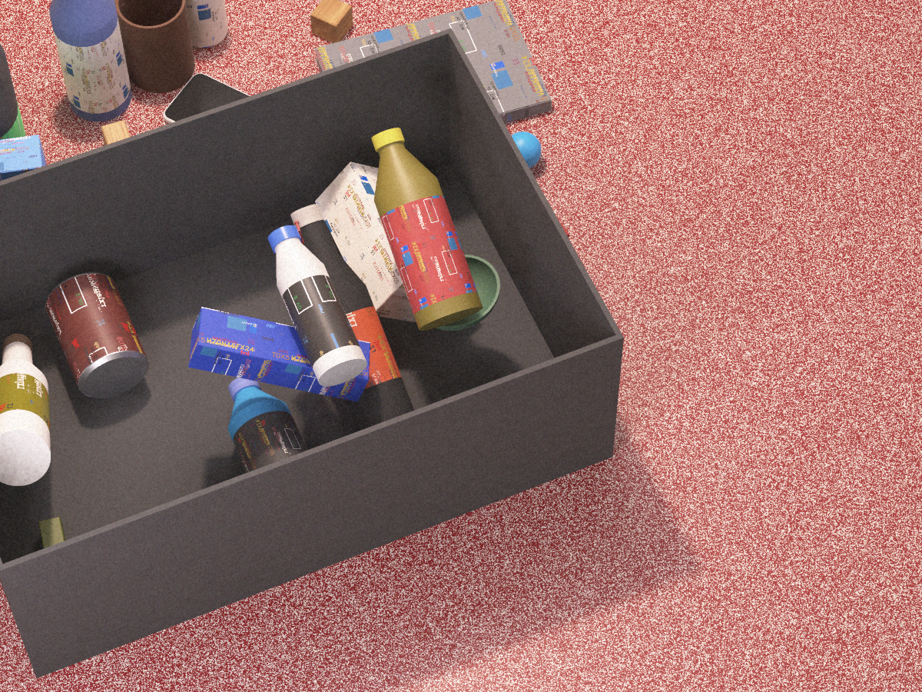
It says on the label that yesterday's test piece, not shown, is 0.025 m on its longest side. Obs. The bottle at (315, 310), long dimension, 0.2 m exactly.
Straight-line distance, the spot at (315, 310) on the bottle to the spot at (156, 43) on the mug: 0.57 m.
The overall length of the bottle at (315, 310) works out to 0.2 m.
